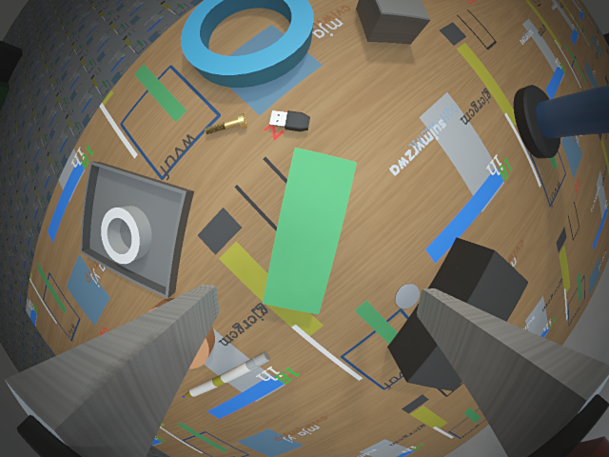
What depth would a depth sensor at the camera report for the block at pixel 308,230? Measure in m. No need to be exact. 0.15 m
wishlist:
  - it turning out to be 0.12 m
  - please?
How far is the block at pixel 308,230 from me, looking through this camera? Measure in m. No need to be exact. 0.15 m
